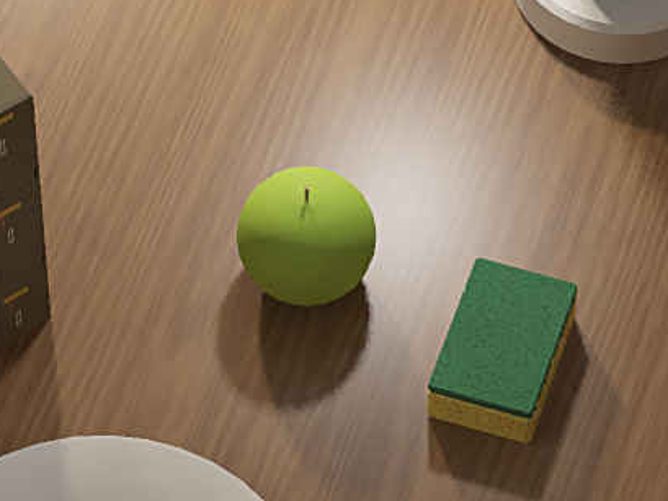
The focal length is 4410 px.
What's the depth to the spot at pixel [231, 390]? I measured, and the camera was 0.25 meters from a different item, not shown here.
2.42 meters
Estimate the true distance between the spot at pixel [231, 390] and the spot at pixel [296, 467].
0.06 meters
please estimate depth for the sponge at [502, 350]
2.4 meters
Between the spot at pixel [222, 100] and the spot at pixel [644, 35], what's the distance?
0.24 meters
